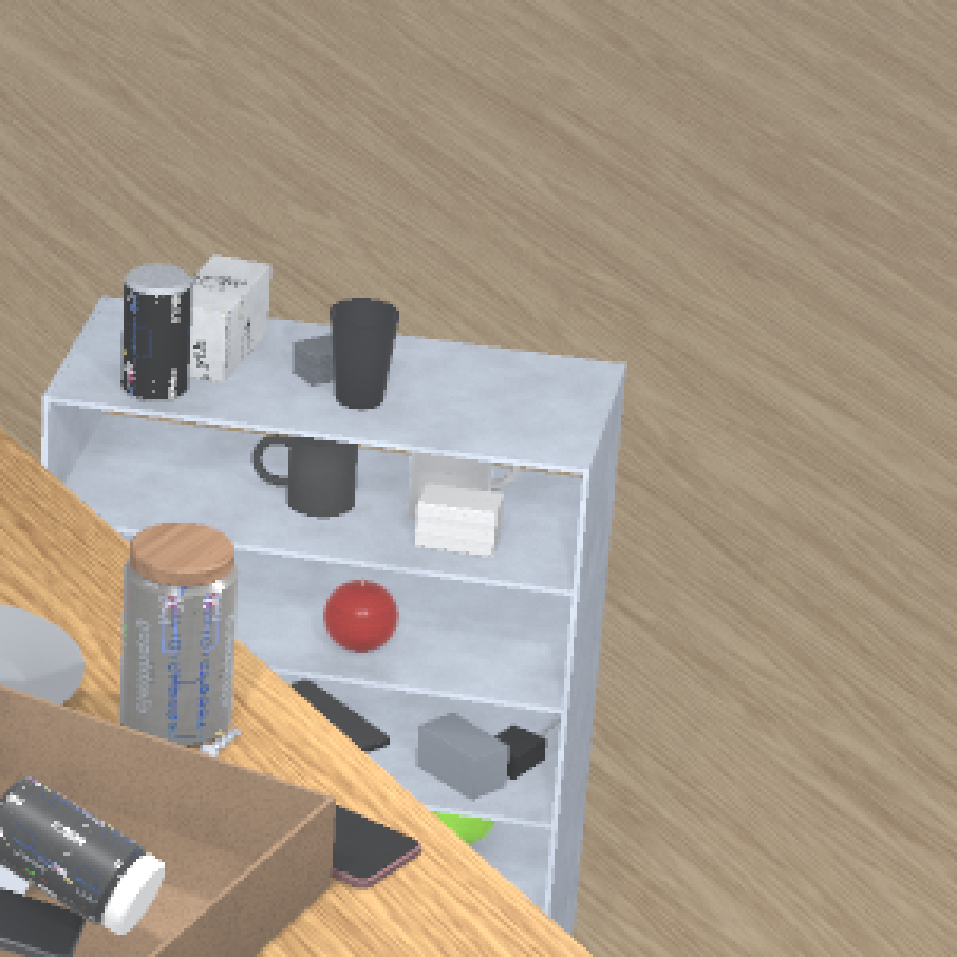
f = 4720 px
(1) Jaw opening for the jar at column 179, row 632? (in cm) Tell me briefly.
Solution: 8 centimetres or so.
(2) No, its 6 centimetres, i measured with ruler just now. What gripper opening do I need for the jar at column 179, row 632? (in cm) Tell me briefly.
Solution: 6 centimetres
